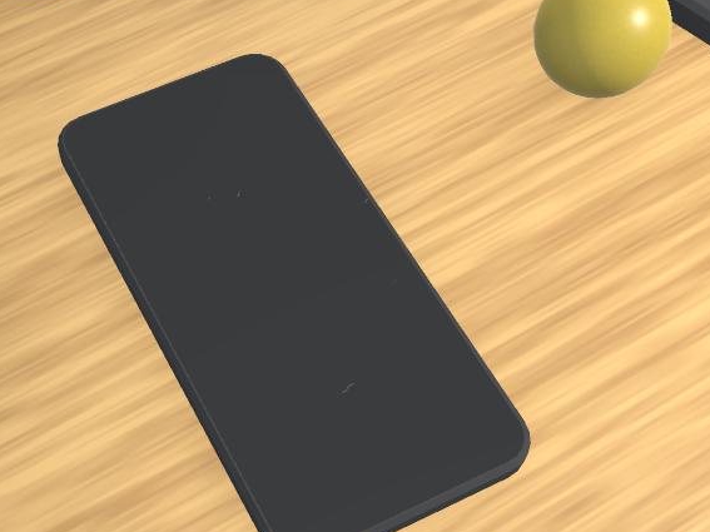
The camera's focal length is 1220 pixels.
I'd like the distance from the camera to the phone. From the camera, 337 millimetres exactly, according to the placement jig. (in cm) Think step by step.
Distance = 33.7 cm (given)
No estimate is needed, so the answer is 33.7 cm.
